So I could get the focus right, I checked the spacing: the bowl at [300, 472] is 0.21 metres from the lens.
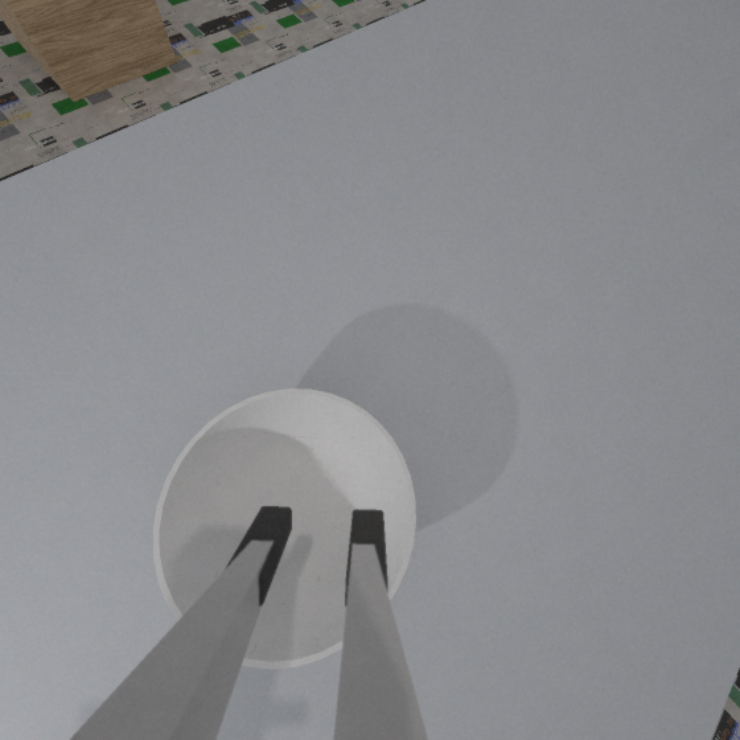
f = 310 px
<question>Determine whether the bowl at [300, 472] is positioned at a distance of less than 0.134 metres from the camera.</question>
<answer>no</answer>
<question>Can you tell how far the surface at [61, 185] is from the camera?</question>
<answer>0.246 metres</answer>
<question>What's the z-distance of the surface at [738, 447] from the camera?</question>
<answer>0.271 metres</answer>
